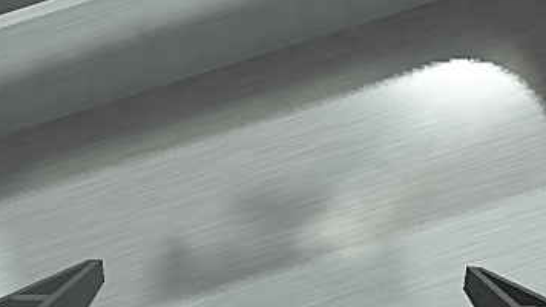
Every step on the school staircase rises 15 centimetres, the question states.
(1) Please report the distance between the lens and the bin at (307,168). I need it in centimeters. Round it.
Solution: Approx. 14 centimetres
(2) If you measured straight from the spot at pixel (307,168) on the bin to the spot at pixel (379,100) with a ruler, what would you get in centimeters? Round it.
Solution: Approx. 3 centimetres
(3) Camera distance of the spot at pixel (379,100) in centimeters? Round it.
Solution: Approx. 14 centimetres
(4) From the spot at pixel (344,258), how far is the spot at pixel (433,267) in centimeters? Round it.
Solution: Approx. 3 centimetres
